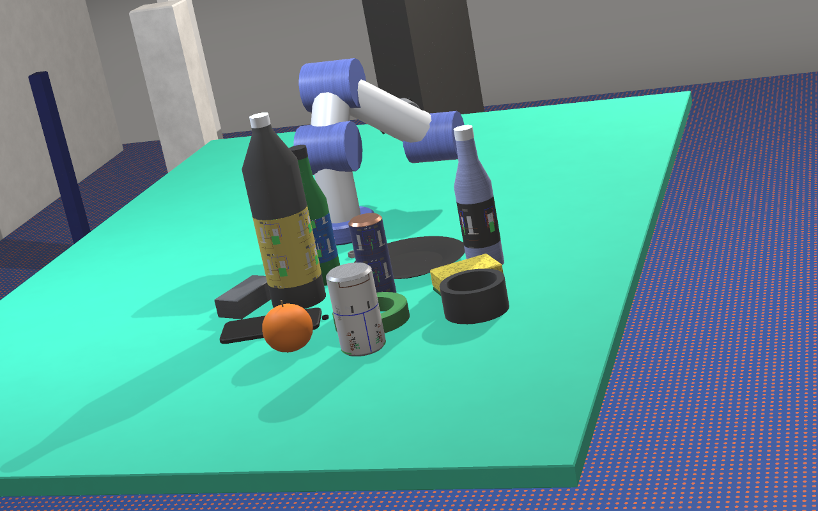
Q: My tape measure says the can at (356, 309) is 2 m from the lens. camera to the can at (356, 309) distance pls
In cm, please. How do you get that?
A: Depth = 200.0 cm, as given
No estimate is needed, so the answer is 200.0 cm.
